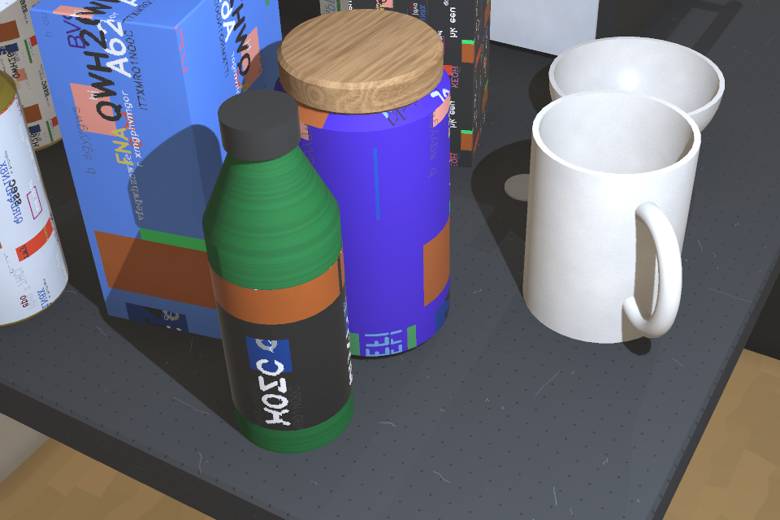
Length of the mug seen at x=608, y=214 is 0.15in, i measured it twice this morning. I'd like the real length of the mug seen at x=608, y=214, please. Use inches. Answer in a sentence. Roughly 4.9in. The 0.15in figure must have the wrong number or unit.
